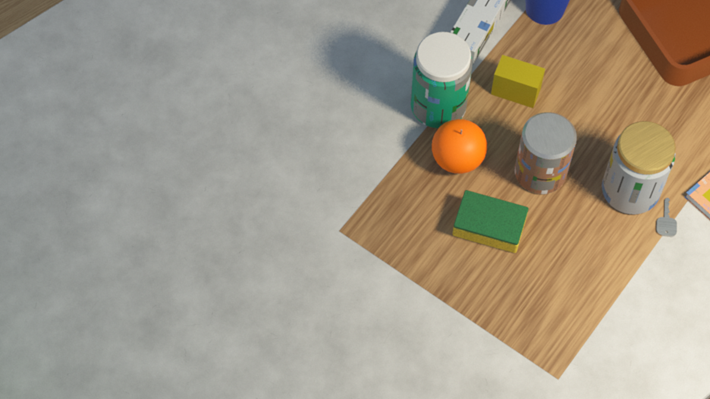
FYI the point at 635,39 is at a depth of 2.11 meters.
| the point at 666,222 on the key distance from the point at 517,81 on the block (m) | 0.29 |
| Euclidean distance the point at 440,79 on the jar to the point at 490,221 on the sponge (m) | 0.21 |
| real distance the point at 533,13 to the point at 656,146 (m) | 0.34 |
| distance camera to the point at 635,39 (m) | 2.11 |
